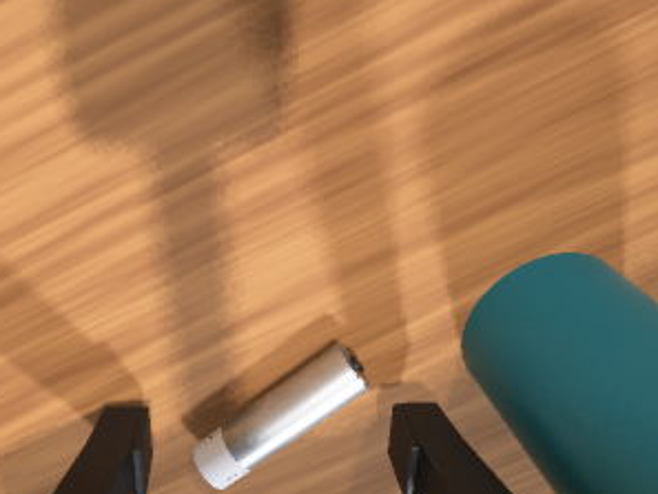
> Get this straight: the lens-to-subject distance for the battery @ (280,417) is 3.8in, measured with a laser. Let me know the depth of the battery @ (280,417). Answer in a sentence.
The camera is 3.8in from the battery @ (280,417).
